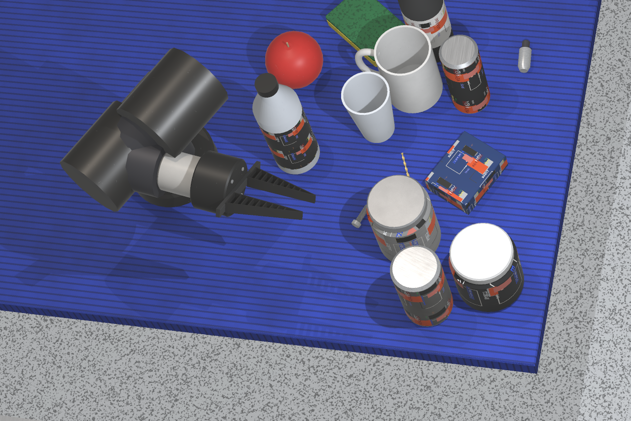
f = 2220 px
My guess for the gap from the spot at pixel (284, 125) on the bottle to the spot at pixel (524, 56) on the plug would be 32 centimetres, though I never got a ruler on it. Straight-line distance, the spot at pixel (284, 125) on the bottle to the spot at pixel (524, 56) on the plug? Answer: It's about 36 centimetres.
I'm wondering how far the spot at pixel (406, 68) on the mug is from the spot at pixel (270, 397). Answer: Looks like 84 centimetres.
